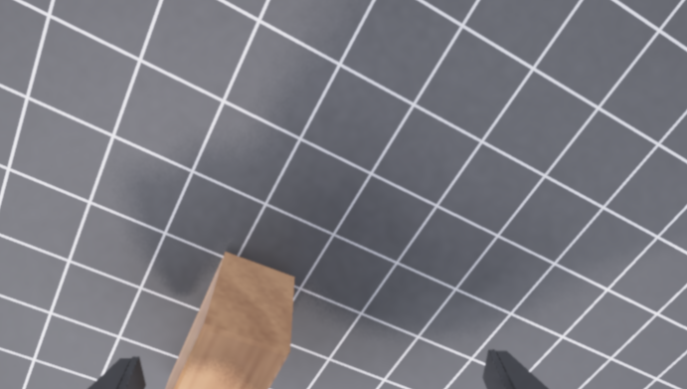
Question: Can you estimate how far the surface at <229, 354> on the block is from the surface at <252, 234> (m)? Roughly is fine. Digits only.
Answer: 0.03

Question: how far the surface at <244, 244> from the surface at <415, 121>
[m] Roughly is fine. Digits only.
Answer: 0.05

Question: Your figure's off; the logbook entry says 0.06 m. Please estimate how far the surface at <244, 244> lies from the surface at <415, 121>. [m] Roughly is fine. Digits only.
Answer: 0.06

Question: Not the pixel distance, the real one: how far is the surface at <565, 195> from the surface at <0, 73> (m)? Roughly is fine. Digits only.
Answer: 0.15

